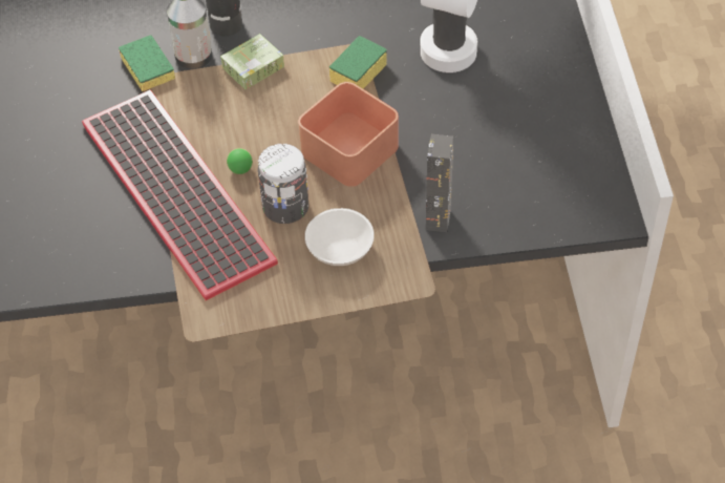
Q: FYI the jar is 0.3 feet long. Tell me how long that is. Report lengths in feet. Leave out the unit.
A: 0.3
